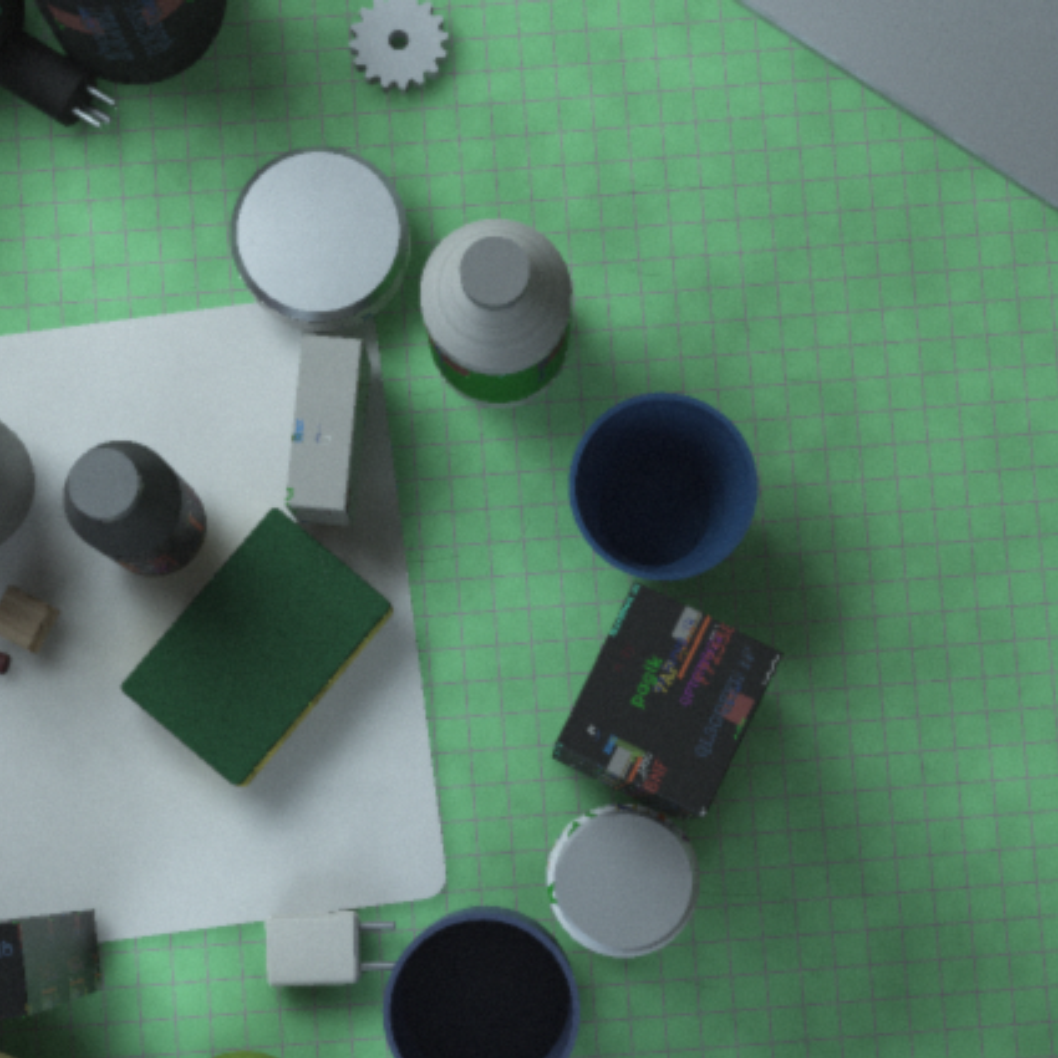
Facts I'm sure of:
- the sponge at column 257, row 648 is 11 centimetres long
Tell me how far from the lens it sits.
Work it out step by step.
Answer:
Real size = 11.0 cm (your figure)
Endpoints: (179, 740), (335, 556)
Apparent size = √((335 - 179)² + (740 - 556)²) = 241 px
Focal length ≈ 2720 px
Distance = focal length · real size / apparent size = 2720 · 11.0 / 241 = 124.1 cm
